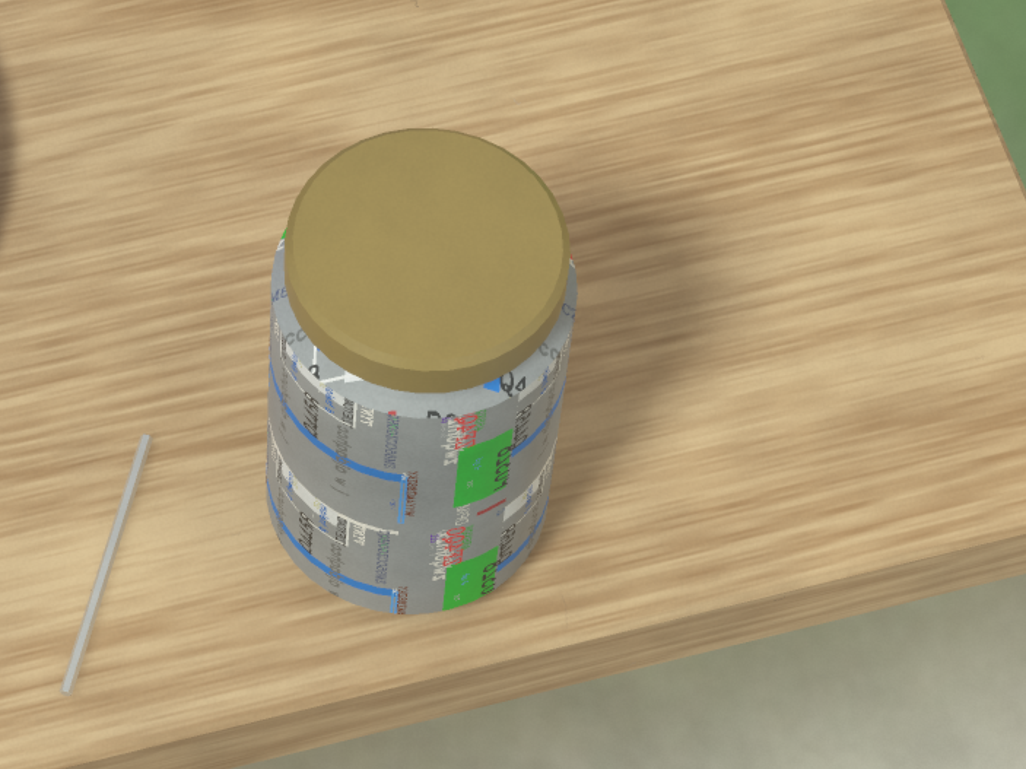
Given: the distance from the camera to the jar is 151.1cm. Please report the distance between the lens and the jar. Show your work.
Distance from the camera ≈ 151.1 cm, as given
So the depth is 151.1 cm.
